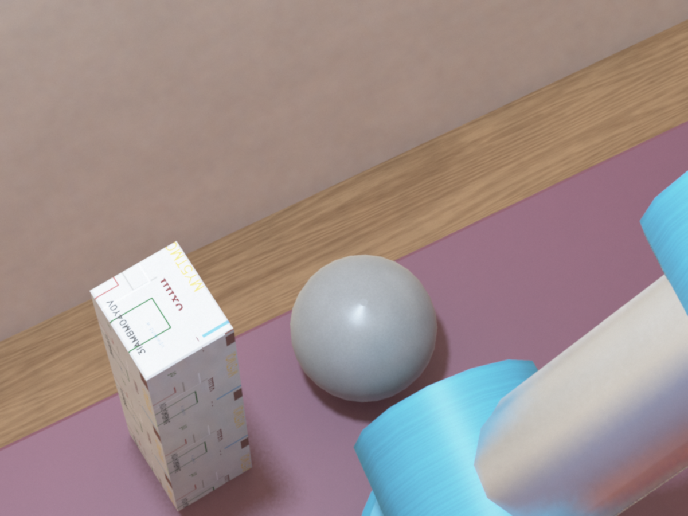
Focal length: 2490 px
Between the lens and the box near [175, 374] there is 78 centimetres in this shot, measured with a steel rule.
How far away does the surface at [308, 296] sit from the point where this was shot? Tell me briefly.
Depth: 89.2 centimetres.
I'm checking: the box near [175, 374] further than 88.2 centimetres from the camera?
no
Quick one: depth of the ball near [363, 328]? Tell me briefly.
That's 87.8 centimetres.
